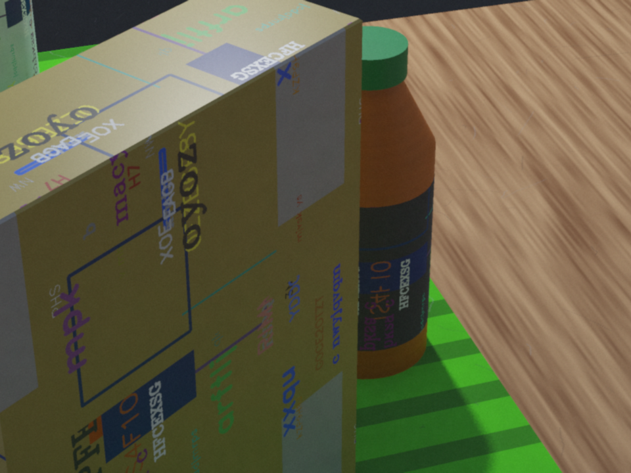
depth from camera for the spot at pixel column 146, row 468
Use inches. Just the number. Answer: 18.8
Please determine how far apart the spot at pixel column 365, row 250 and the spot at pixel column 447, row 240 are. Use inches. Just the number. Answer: 5.3
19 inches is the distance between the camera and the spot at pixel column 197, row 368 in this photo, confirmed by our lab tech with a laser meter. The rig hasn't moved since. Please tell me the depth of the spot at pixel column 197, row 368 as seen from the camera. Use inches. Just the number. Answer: 19
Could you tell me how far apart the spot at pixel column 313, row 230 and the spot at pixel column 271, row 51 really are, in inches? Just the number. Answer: 2.7
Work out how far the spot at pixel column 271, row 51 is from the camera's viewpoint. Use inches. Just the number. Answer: 18.5
